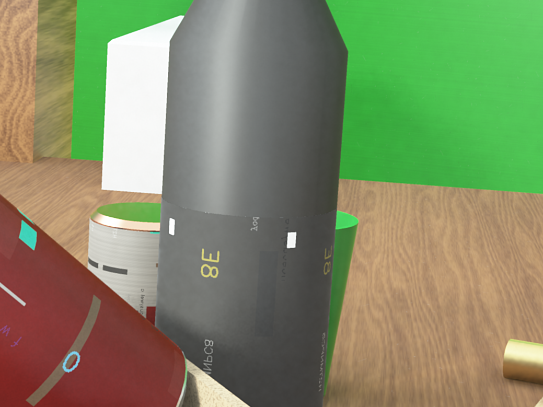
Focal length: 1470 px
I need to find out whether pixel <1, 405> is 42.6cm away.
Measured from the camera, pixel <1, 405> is 51.5cm away.
